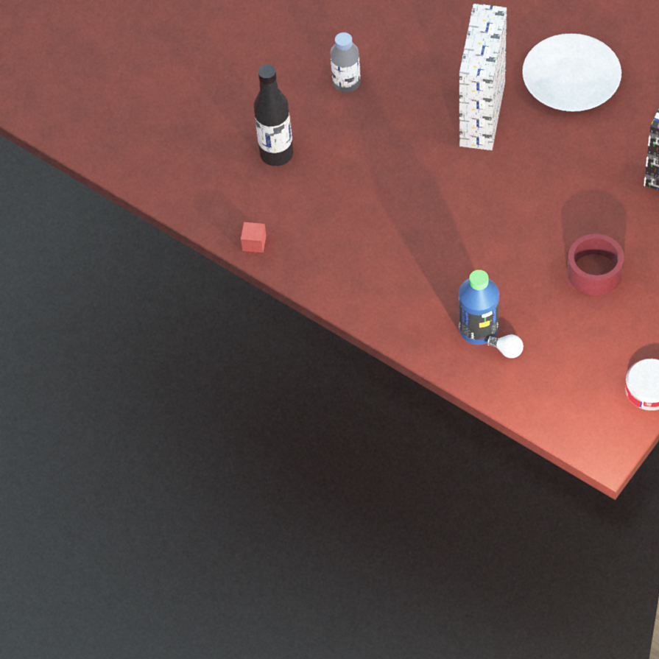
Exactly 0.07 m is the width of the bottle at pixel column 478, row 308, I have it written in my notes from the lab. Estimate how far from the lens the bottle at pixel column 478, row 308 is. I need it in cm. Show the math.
Physical size ≈ 7.0 cm (as stated)
Edge pixels: (459, 307), (498, 307)
Size in pixels = 498 - 459 = 39 px
Focal length ≈ 2310 px
Distance = focal length * physical size / size in pixels = 2310 * 7.0 / 39 = 414.6 cm
